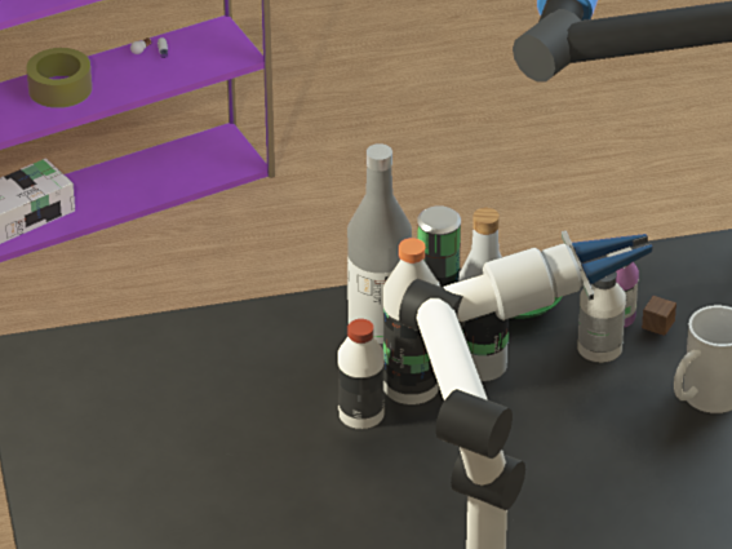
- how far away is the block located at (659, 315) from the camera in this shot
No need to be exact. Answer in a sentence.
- Along the camera's viewing axis, the block located at (659, 315) is 3.7 m out.
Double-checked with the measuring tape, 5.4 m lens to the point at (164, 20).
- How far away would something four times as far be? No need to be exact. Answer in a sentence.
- That would be 21.6 m.
